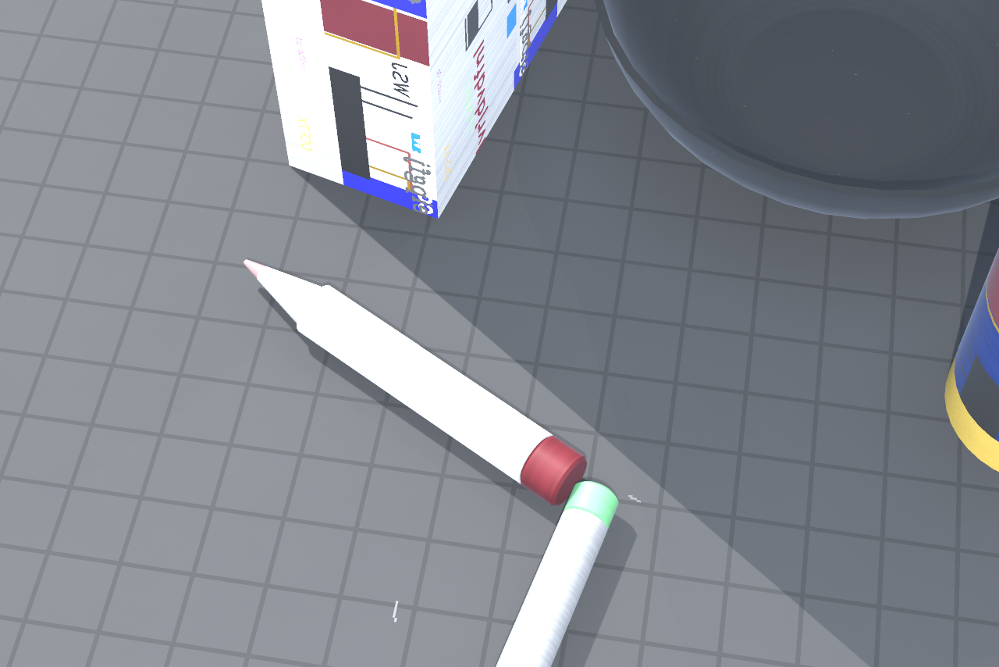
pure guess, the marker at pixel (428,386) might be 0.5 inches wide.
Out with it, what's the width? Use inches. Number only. 0.7
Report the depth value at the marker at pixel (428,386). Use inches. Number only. 21.4
